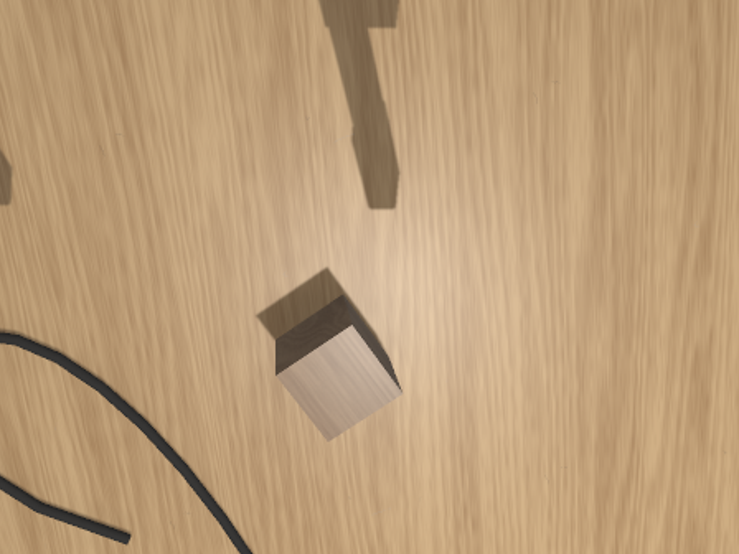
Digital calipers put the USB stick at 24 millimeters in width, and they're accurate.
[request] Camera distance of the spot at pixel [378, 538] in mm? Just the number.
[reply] 322
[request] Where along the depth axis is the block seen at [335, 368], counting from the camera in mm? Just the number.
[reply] 258
